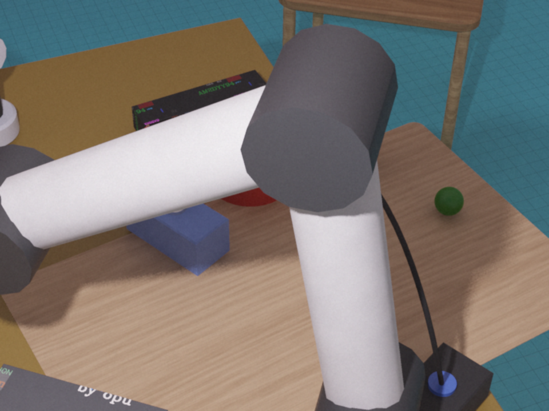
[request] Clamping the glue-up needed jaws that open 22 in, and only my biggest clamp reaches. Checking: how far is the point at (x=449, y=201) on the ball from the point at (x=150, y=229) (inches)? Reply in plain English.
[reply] Around 14.8 in, point to point.
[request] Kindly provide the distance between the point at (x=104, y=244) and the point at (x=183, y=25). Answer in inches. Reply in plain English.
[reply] That's roughly 70.1 in.
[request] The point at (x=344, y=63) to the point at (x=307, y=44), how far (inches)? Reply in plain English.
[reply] 1.4 in or so.
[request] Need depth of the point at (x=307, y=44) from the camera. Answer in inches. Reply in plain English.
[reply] Around 29.6 in.
